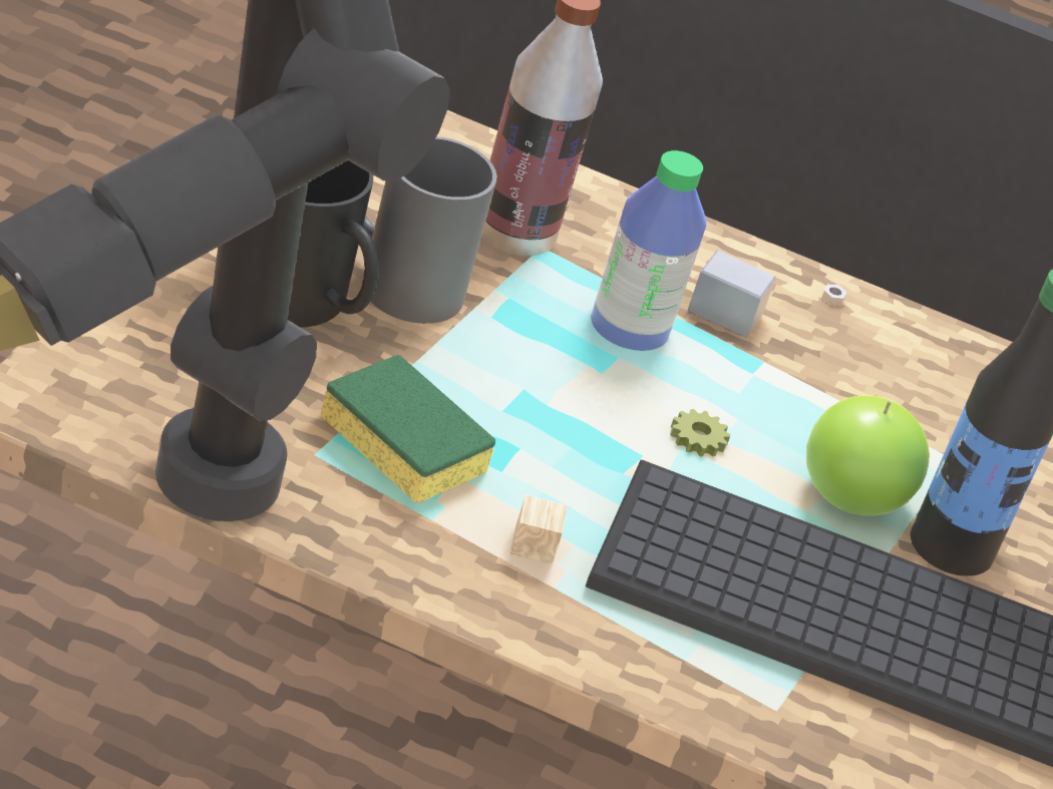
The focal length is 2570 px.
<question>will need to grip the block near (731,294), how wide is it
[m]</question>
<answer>0.05 metres.</answer>
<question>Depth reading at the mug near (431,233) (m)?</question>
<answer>1.77 metres.</answer>
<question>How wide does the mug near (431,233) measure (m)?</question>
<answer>0.07 metres.</answer>
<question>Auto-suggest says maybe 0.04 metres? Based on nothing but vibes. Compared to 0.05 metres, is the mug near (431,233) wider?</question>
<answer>Yes.</answer>
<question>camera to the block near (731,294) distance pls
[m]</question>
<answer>1.88 metres.</answer>
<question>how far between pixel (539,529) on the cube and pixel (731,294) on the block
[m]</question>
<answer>0.32 metres.</answer>
